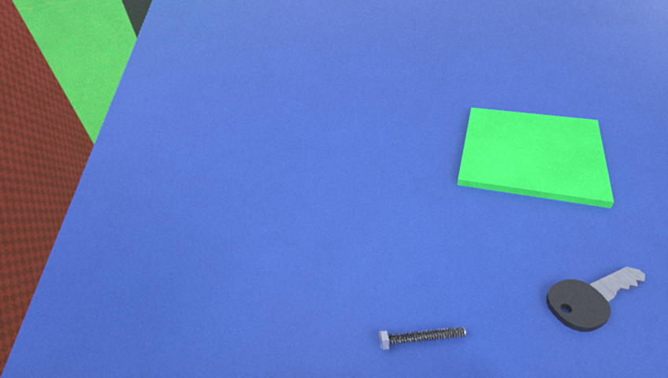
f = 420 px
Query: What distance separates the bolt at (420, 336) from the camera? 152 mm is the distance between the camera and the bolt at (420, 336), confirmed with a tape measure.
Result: 152 mm
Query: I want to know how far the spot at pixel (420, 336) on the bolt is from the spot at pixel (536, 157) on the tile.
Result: 123 mm
